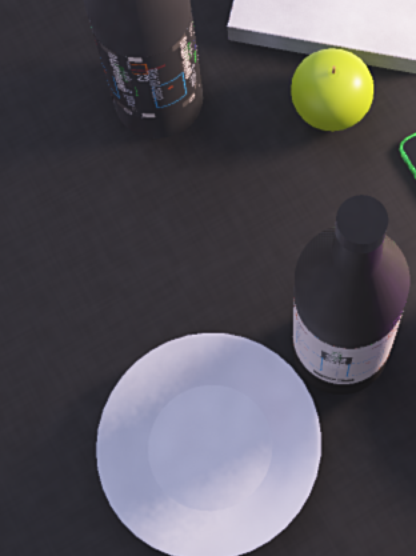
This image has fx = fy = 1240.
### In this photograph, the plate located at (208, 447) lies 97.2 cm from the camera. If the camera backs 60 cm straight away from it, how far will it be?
157.2 cm

